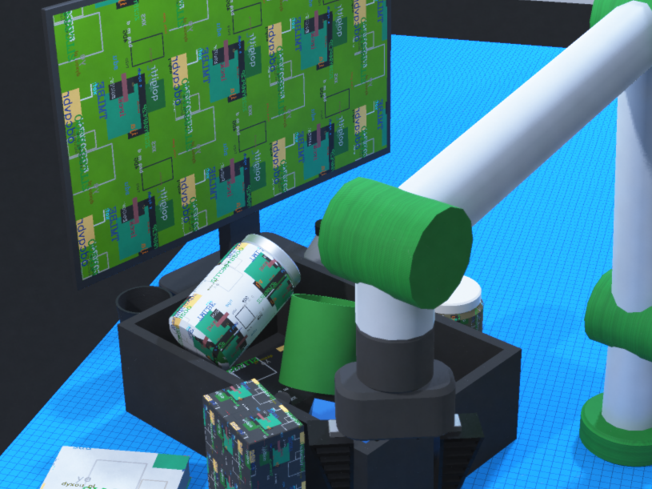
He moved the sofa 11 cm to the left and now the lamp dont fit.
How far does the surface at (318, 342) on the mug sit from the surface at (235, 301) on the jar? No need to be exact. 10 cm.
